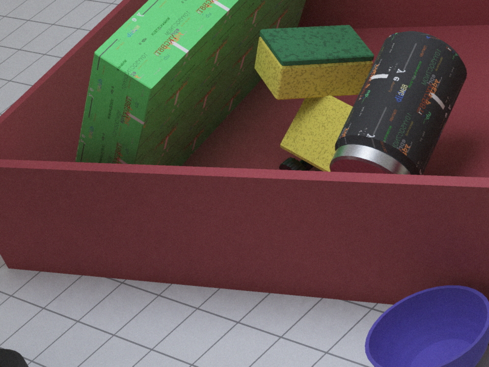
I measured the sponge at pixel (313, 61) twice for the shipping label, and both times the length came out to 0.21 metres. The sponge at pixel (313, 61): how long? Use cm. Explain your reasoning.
Physical size ≈ 21.0 cm (given)
Answer: 21.0 cm
